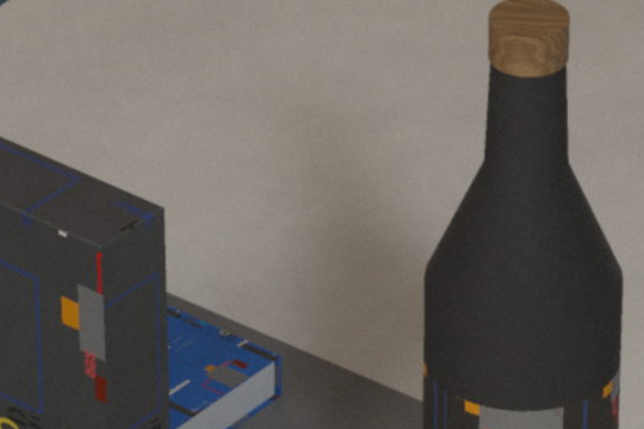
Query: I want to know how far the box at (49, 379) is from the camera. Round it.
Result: 7 ft from the camera.
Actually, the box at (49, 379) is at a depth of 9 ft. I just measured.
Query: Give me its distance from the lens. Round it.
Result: You said it's 9 ft.
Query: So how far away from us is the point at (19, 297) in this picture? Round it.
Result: The camera is 9 ft from the point at (19, 297).
